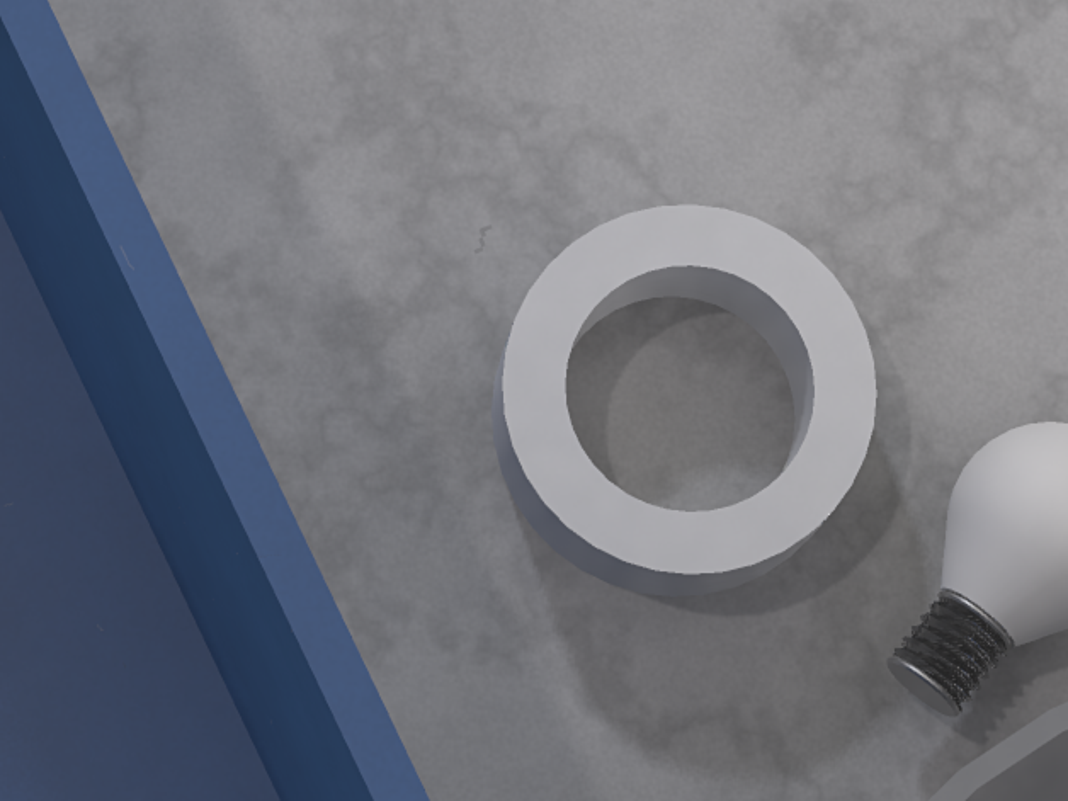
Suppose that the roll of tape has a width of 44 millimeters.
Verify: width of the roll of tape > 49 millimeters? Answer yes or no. No.
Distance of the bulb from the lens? 545 millimeters.
